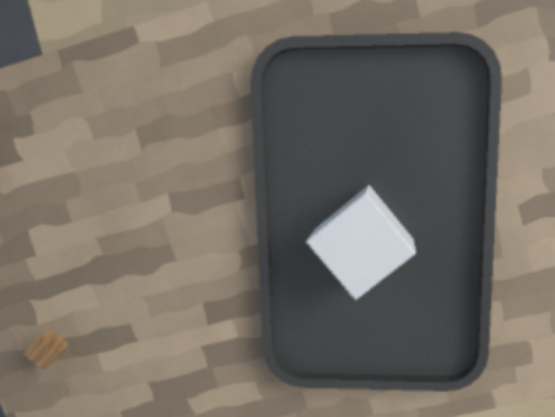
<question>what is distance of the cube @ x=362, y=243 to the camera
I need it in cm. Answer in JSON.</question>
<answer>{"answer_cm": 32.7}</answer>
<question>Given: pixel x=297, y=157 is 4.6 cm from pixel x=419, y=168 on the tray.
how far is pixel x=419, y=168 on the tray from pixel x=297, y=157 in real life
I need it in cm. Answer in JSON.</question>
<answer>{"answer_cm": 4.6}</answer>
